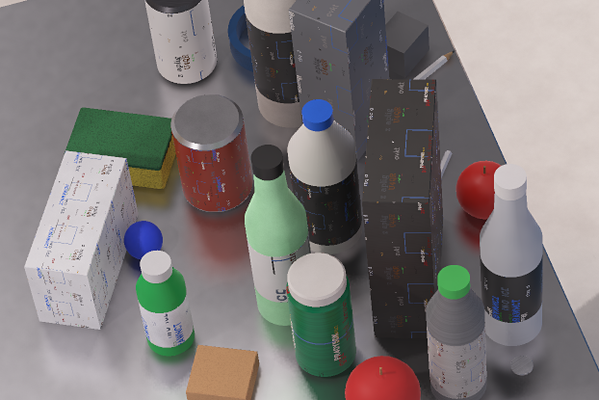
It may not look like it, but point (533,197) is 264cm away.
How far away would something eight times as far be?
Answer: It works out to 2112cm.
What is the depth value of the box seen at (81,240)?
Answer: It's 176cm away.
